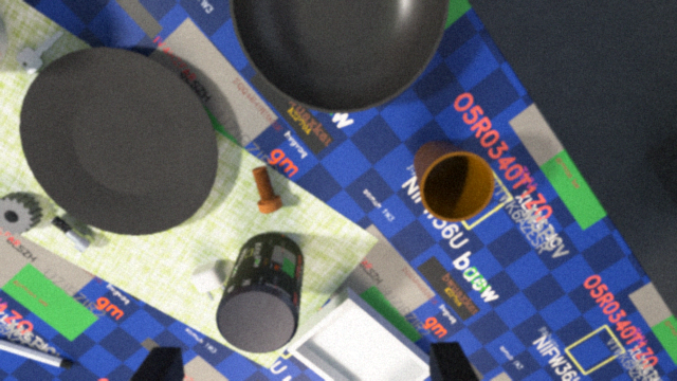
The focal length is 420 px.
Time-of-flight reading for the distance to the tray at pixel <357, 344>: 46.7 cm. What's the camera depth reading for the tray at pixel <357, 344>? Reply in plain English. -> Along the camera's viewing axis, the tray at pixel <357, 344> is 46.7 cm out.
